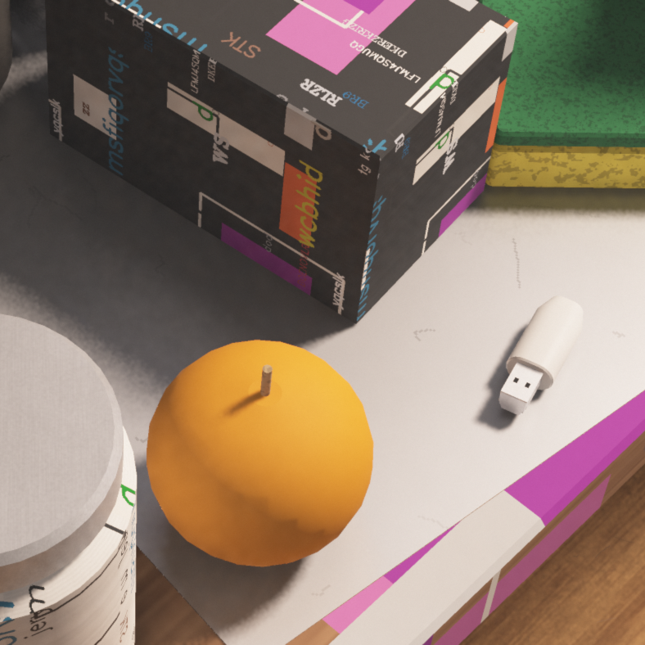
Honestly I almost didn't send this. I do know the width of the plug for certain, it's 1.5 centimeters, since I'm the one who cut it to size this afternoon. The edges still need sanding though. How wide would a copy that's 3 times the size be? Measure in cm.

4.5 centimeters

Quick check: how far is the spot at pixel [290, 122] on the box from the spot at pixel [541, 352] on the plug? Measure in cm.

10.6 centimeters

